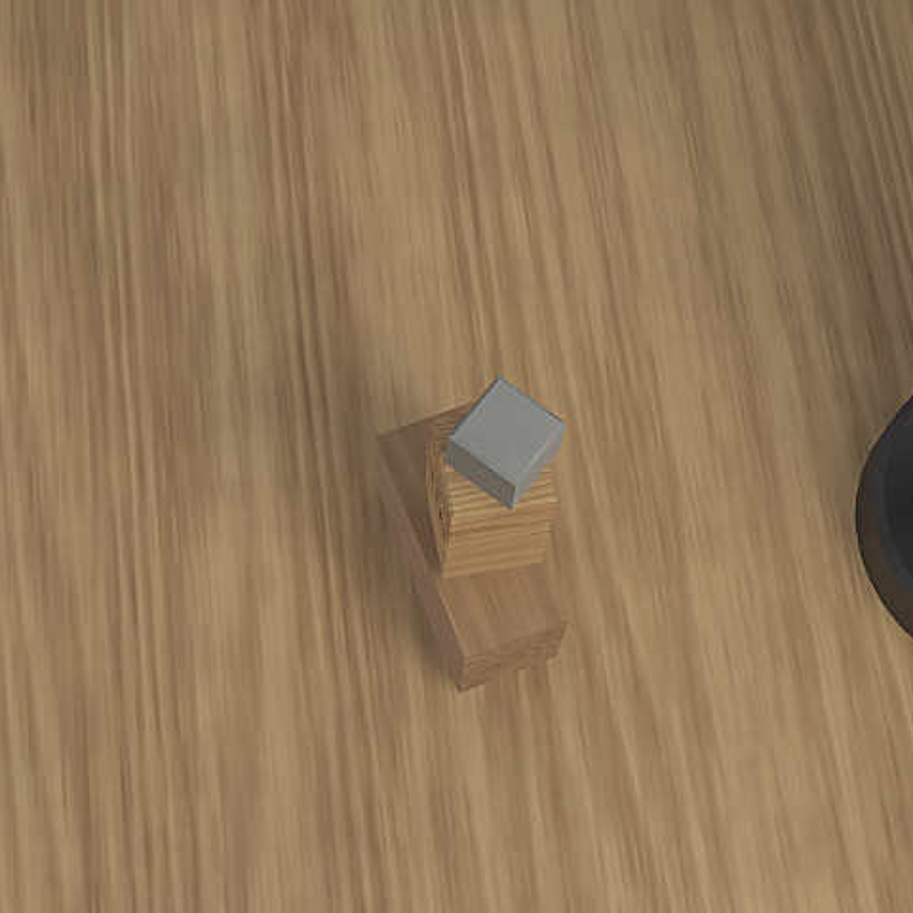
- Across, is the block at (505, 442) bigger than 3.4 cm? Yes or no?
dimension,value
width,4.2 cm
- Yes.
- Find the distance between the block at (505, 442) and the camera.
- 80.8 cm.
